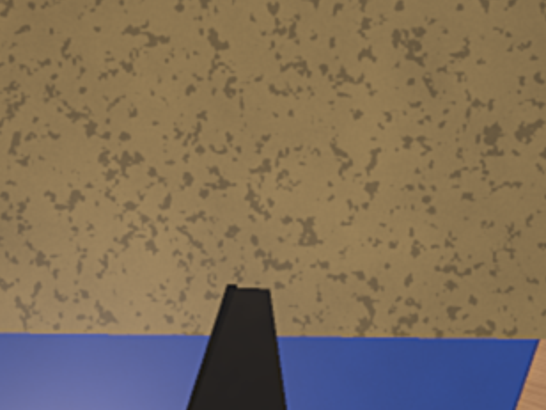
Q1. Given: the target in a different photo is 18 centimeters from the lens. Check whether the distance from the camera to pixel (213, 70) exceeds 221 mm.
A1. Nope.

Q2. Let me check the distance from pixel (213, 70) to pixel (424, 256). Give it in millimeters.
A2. 79 mm.

